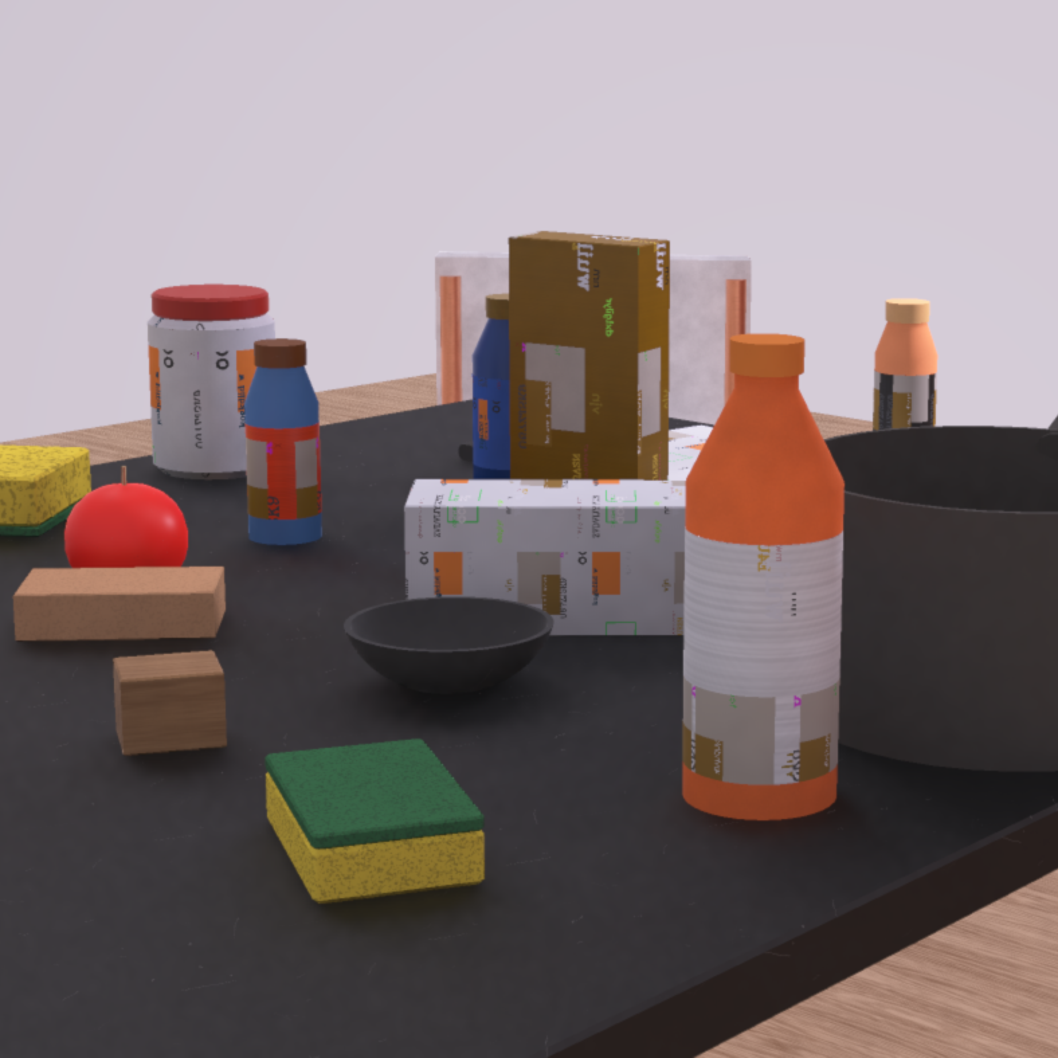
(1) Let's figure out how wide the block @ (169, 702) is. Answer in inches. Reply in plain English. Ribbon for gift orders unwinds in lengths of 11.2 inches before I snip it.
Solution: In reality, the block @ (169, 702) is 1.8 inches wide.
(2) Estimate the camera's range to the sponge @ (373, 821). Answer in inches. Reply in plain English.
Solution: The depth of the sponge @ (373, 821) is 35 inches.
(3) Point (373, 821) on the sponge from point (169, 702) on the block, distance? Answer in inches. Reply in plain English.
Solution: In the real scene, point (373, 821) on the sponge and point (169, 702) on the block are separated by 7.6 inches, point to point.
